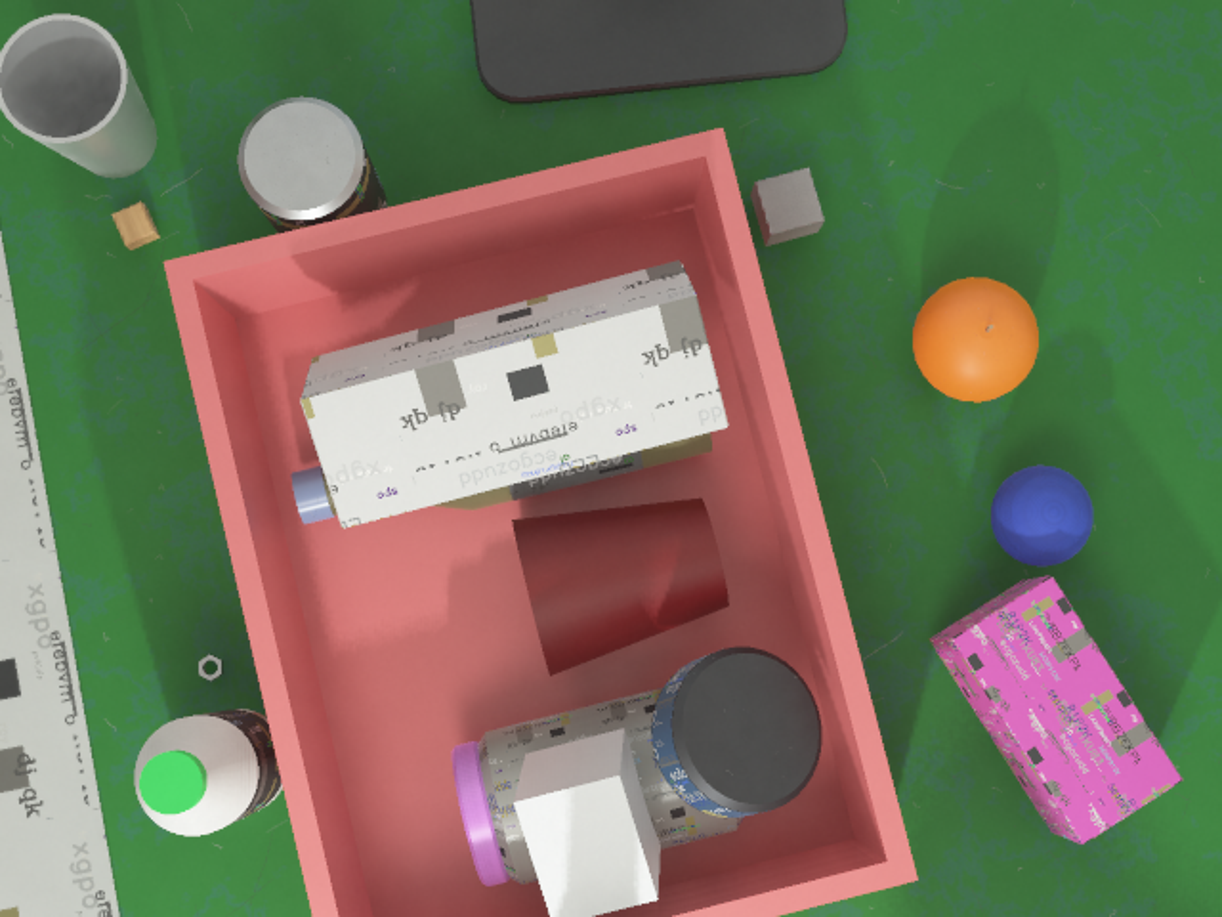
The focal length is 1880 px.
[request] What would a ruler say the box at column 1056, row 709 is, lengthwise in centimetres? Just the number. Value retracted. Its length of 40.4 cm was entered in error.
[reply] 13.4
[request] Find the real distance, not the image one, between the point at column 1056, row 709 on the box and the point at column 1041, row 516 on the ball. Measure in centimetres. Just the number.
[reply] 10.6
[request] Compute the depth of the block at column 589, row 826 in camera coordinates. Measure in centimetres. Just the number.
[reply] 92.6
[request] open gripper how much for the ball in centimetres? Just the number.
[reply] 5.5
